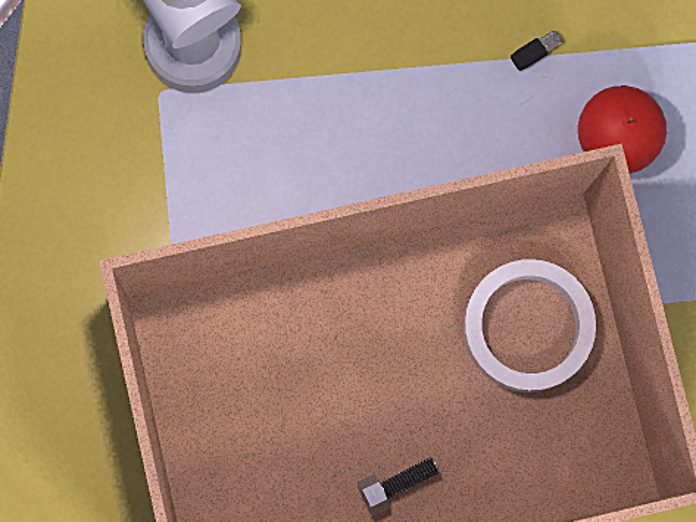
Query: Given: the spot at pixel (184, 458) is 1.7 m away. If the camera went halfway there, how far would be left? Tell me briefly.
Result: That would be 0.85 m.
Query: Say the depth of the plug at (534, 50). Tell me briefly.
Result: It's 1.74 m away.
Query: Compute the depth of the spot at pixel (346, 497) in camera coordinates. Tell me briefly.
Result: That's 1.7 m.
